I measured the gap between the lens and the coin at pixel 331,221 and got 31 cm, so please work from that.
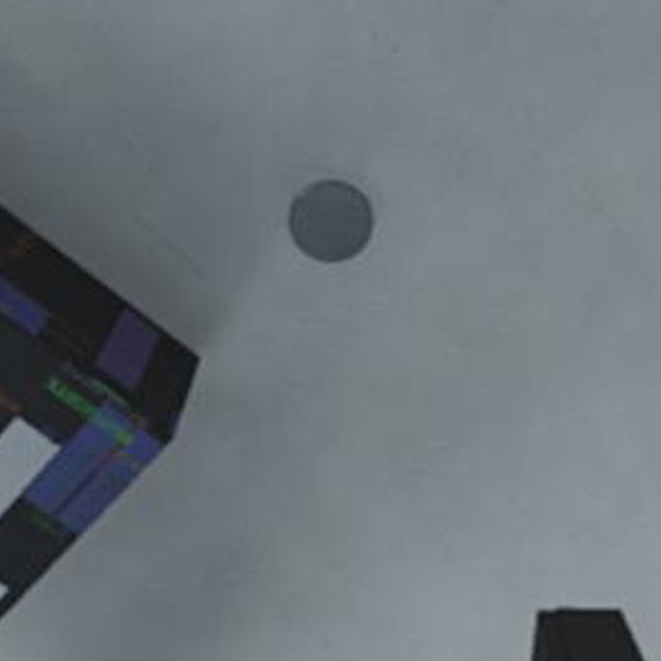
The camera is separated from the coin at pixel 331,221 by 31 cm.
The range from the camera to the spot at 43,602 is 38 cm.
